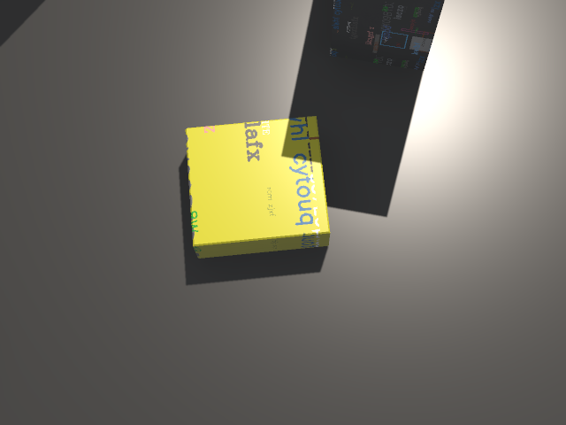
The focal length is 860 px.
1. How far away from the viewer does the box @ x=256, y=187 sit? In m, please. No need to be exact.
0.48 m from the camera.
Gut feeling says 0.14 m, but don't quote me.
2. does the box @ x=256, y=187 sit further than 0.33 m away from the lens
yes
